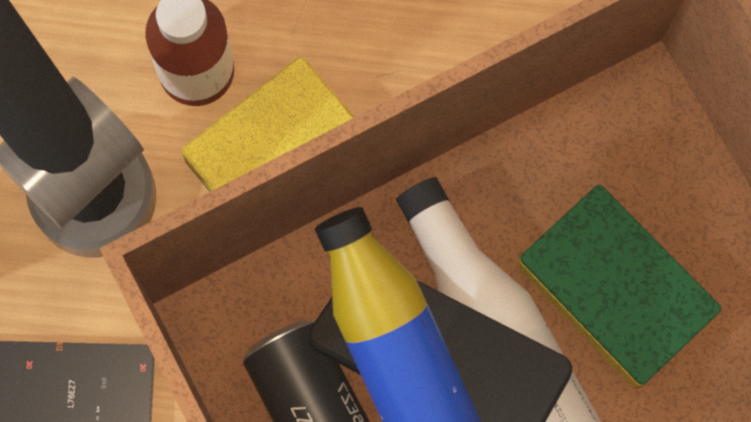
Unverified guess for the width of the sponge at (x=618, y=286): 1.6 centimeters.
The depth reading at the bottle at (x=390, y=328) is 100.5 centimeters.
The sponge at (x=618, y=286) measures 7.6 centimeters across.
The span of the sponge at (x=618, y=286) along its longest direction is 11 centimeters.
